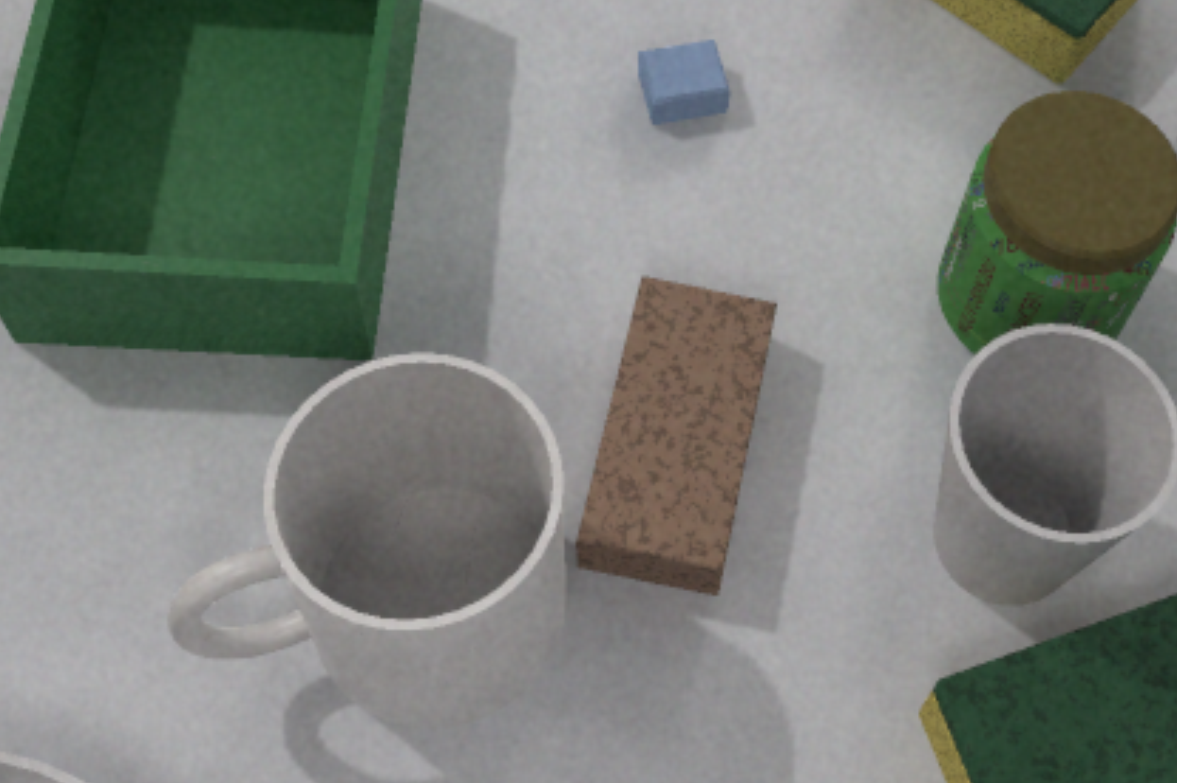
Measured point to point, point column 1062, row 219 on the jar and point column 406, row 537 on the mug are 0.247 m apart.
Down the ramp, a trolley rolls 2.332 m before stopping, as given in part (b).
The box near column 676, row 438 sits 0.619 m from the camera.
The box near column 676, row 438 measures 0.049 m across.
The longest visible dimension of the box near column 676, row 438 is 0.105 m.
